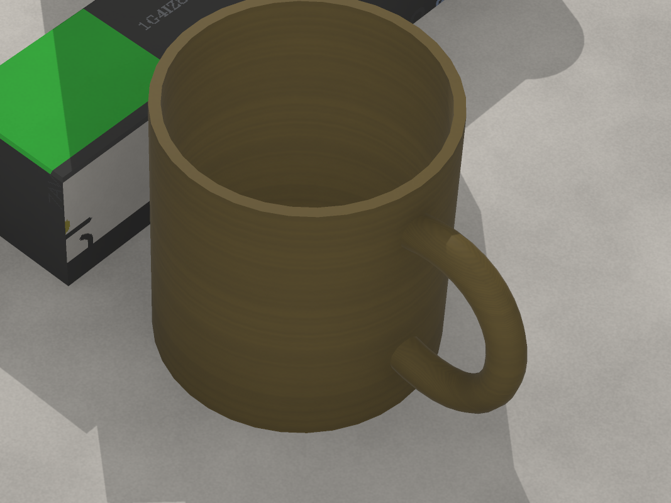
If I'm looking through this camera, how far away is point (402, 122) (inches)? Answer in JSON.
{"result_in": 26}

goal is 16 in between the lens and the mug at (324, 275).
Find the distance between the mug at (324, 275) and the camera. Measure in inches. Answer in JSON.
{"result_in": 24}

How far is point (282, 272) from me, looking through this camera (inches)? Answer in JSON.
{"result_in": 24}

